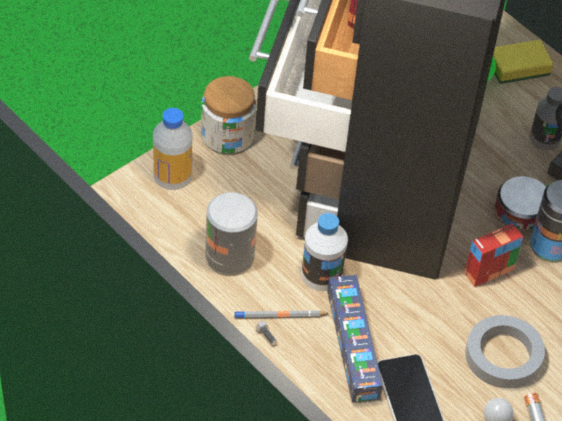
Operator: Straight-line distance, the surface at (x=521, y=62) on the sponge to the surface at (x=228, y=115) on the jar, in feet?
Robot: Around 1.7 ft, point to point.
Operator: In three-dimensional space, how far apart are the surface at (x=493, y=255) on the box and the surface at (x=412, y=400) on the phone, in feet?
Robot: My estimate is 0.9 ft.
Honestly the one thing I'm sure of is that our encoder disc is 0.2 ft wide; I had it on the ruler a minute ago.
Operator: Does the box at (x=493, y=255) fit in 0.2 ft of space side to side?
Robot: No
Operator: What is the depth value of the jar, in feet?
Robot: 8.3 ft or so.
